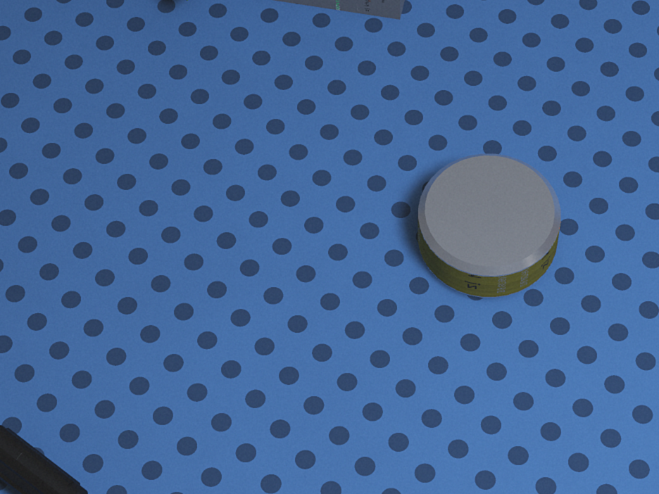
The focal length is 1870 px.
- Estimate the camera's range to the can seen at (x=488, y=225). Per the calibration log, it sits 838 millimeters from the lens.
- 838 millimeters
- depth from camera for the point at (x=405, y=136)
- 895 millimeters
